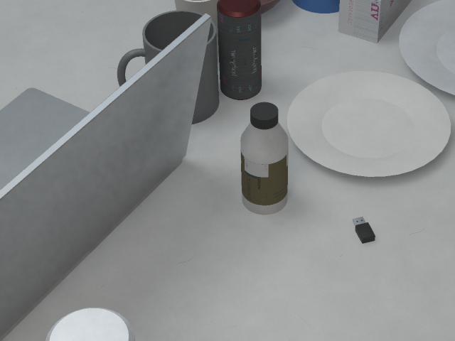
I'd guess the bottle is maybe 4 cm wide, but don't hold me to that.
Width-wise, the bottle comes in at 5 cm.
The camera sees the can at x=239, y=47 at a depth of 126 cm.
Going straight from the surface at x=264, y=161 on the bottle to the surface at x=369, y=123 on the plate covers 21 cm.
